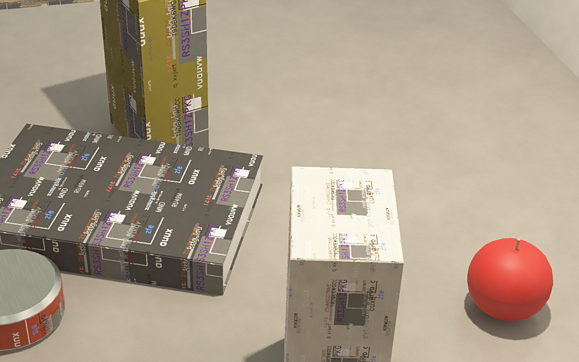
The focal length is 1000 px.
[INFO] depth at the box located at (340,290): 60.9 cm
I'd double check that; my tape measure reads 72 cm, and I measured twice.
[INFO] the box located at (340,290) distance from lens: 72 cm
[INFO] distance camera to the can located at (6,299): 87.7 cm
